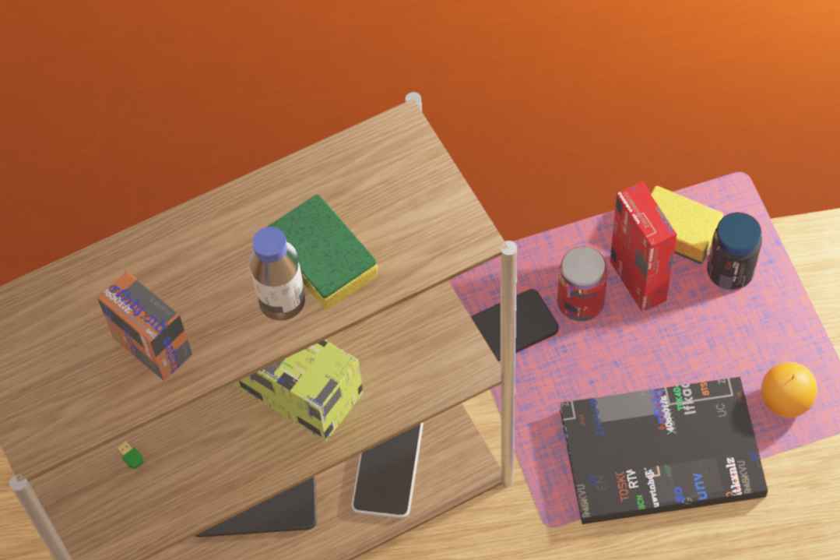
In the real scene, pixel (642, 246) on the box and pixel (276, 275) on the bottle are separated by 0.71 meters, point to point.
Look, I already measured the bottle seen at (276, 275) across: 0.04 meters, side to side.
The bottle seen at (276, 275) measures 0.04 meters across.
